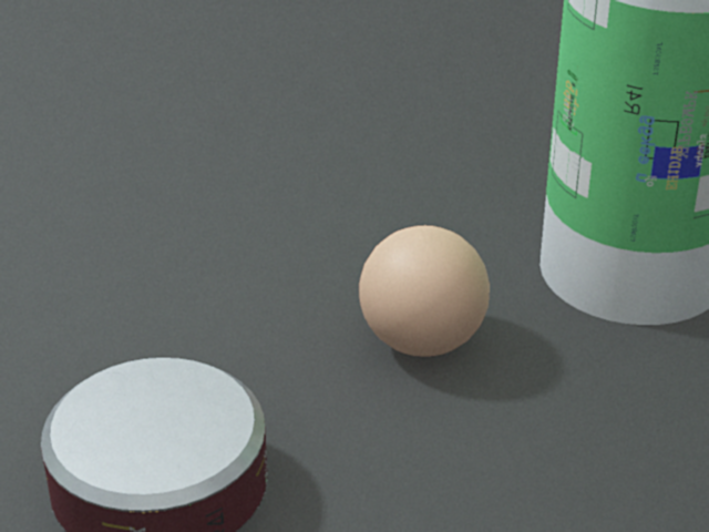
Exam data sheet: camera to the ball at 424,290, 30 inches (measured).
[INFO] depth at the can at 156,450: 26.8 inches.
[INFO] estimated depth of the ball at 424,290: 30 inches.
